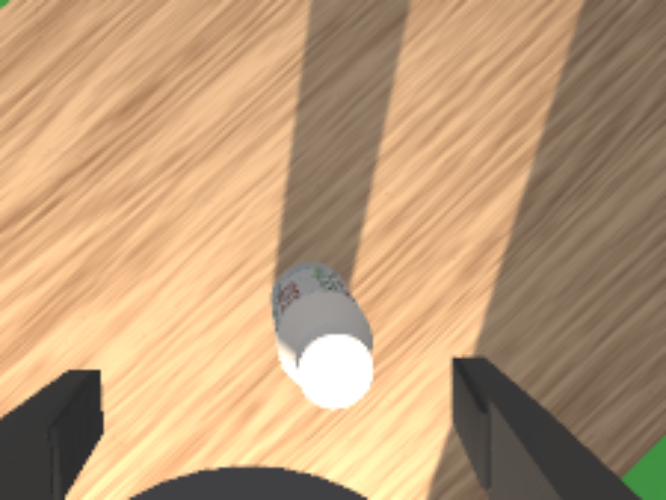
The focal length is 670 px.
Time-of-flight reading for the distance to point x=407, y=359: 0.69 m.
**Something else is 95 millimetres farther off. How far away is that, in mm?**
785

